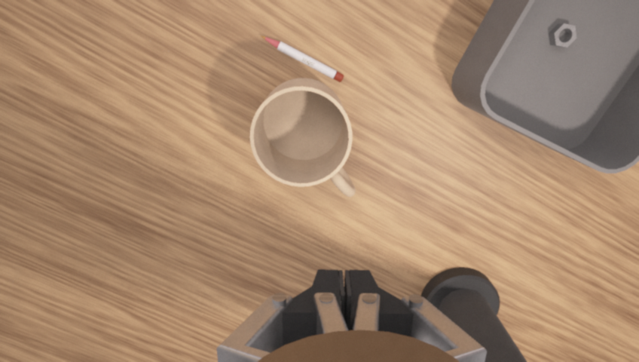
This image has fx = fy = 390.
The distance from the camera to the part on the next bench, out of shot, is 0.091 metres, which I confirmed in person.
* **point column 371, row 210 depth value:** 0.436 metres.
